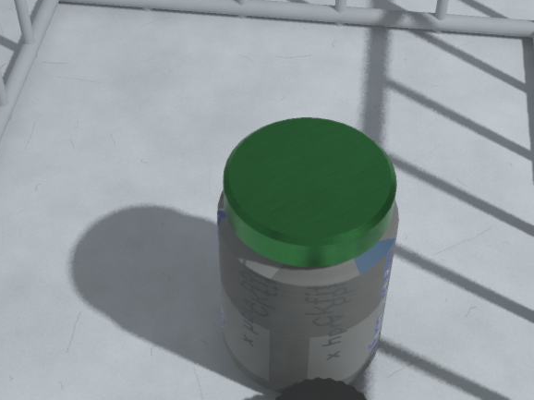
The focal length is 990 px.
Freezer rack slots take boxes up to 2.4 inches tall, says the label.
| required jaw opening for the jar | 2.4 inches |
